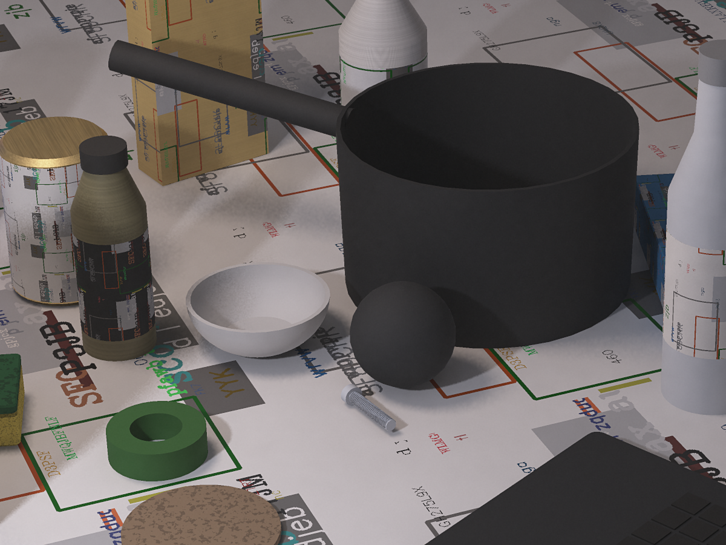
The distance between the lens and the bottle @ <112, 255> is 5.1 ft.
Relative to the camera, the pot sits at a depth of 5.7 ft.
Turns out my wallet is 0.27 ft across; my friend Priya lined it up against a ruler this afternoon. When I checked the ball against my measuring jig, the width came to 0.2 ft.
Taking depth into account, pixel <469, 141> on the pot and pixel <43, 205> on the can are 1 ft apart.
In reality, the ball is 0.2 ft wide.
